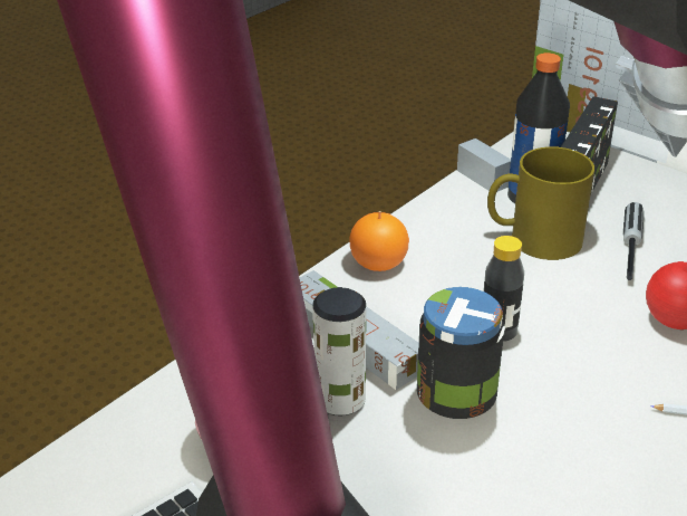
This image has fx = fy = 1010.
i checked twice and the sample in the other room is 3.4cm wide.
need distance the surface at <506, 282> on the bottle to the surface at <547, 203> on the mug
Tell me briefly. Estimated: 17.5cm.
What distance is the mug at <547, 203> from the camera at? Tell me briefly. Depth: 123.7cm.
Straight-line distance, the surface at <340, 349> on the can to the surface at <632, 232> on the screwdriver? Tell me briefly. Estimated: 48.8cm.
